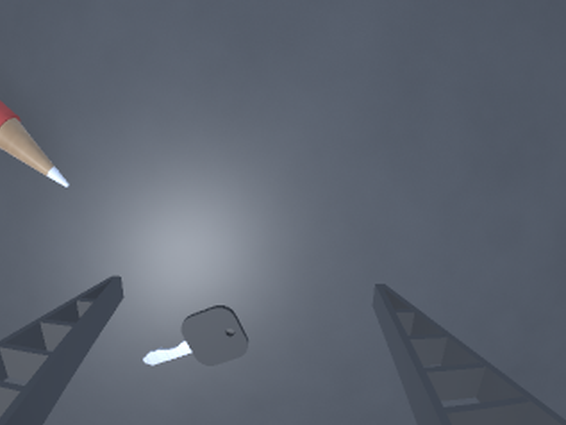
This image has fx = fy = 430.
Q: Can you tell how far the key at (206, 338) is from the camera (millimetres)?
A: 186 millimeters
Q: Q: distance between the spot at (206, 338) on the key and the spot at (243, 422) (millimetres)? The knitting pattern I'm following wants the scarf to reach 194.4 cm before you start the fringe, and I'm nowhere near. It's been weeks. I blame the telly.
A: 52 millimeters
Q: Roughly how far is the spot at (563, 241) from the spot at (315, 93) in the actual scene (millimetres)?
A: 135 millimeters
